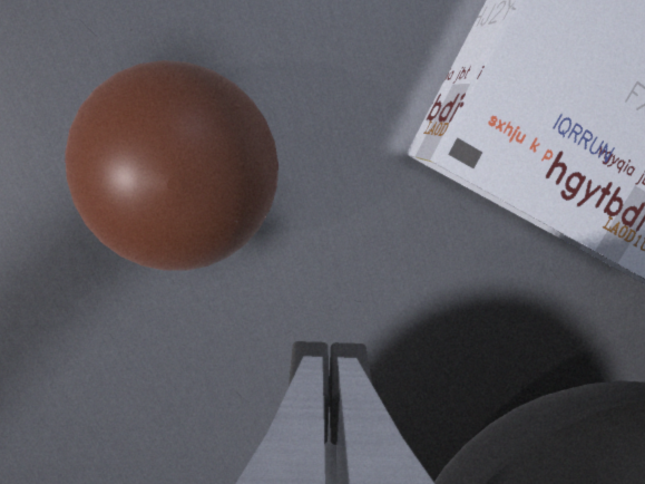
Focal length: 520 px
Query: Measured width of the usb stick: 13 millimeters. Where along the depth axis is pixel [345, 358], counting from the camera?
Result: 129 millimeters
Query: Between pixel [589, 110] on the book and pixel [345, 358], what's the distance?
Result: 137 millimeters
